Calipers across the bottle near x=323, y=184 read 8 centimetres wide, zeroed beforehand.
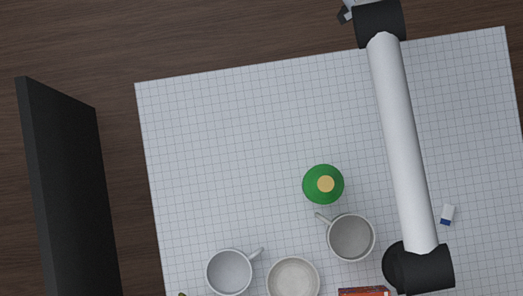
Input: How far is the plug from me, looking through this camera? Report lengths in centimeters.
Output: Approx. 294 centimetres.
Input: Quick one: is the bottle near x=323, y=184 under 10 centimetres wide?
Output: Yes.
